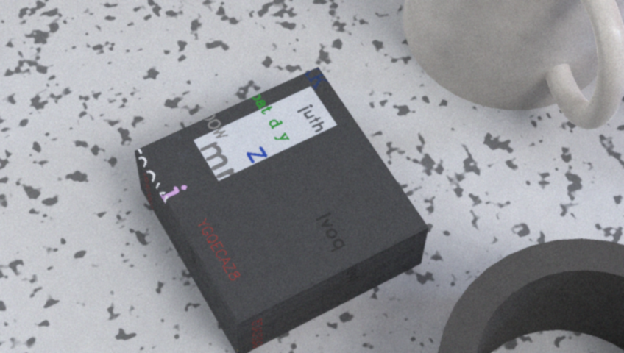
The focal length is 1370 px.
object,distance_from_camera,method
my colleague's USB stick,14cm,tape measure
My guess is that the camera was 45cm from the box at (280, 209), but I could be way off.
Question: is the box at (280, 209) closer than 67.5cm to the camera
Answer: Yes

